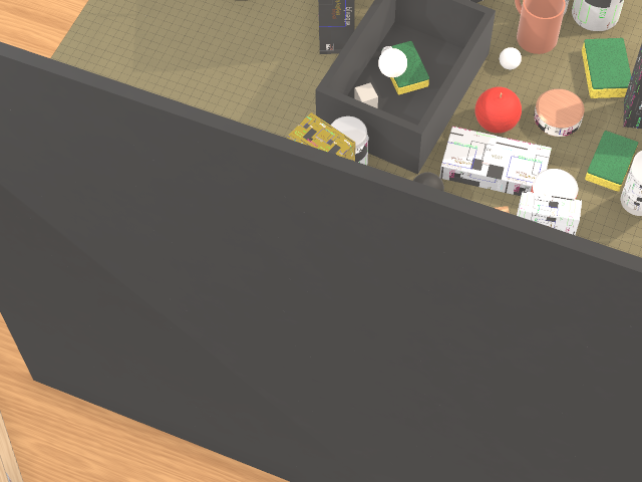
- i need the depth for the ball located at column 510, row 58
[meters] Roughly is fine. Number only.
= 2.3
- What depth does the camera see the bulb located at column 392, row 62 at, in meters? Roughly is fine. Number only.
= 2.3
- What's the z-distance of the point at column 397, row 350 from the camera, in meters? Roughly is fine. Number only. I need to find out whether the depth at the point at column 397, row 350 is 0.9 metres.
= 2
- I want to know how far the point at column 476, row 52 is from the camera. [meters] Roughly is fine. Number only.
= 2.3
